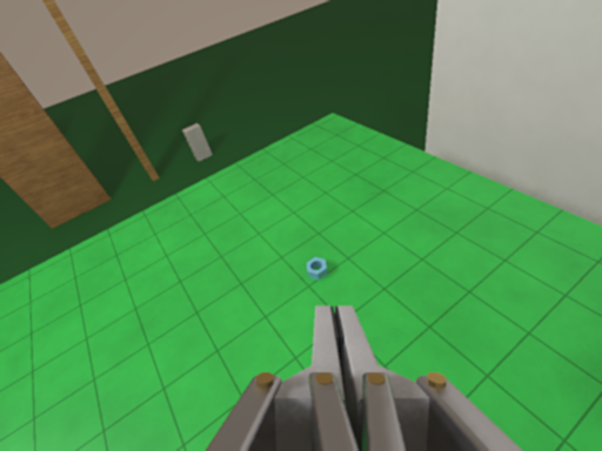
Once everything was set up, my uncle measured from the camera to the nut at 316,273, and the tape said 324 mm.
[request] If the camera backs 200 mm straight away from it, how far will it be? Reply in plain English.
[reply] That would be 524 mm.
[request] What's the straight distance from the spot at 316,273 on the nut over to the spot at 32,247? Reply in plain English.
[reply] The spot at 316,273 on the nut and the spot at 32,247 are 2108 mm apart.
